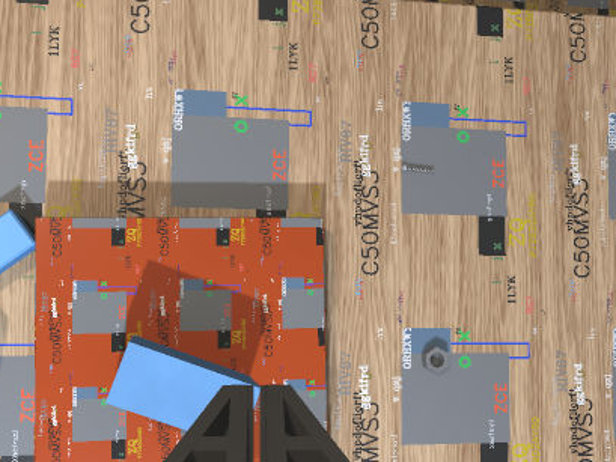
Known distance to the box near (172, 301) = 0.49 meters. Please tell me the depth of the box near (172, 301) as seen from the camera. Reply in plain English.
The camera is 0.49 meters from the box near (172, 301).
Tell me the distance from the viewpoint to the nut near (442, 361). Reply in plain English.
0.563 meters.
